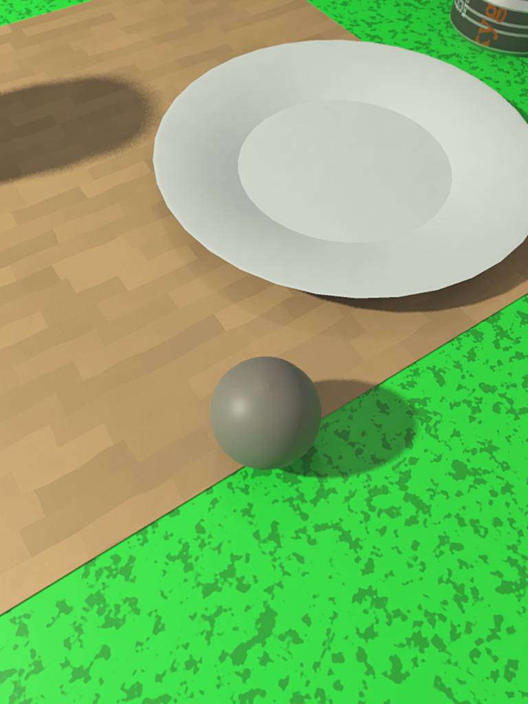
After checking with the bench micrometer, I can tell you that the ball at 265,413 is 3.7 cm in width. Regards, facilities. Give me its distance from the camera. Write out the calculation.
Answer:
Physical size = 3.7 cm (given)
Edges: (209, 413), (321, 413)
Size in pixels = 321 - 209 = 112 px
Focal length ≈ 540 px
Depth = focal length × physical size / size in pixels = 540 × 3.7 / 112 = 17.8 cm
